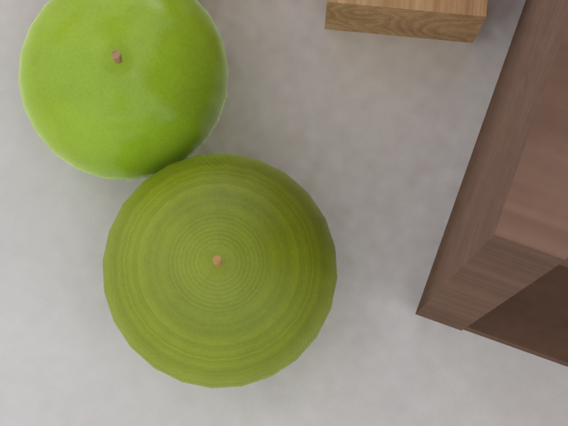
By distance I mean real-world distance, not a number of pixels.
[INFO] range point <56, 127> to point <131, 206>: 3.3 cm.
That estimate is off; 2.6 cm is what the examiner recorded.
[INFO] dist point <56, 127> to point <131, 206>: 2.6 cm.
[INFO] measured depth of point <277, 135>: 62.5 cm.
